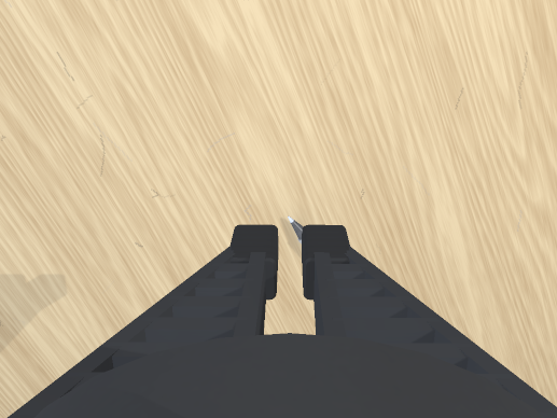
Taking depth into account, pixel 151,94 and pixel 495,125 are 148 mm apart.
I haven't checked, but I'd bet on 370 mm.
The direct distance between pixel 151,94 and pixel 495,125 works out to 148 mm.
